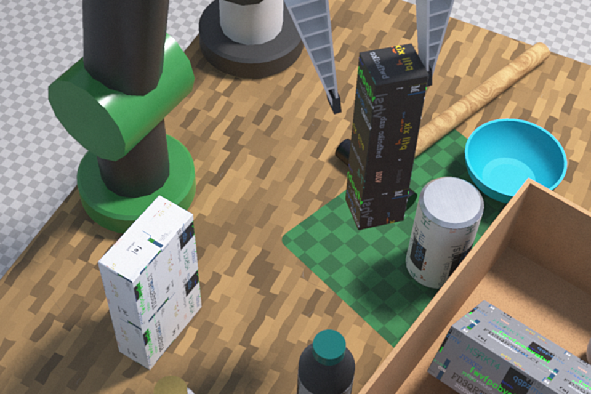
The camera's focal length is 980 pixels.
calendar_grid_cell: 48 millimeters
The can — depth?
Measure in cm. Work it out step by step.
Actual size ≈ 6.4 cm
Edge pixels: (413, 226), (474, 239)
Apparent size = √((474 - 413)² + (239 - 226)²) = 62 px
Distance = focal length · actual size / apparent size = 980 · 6.4 / 62 = 101.2 cm
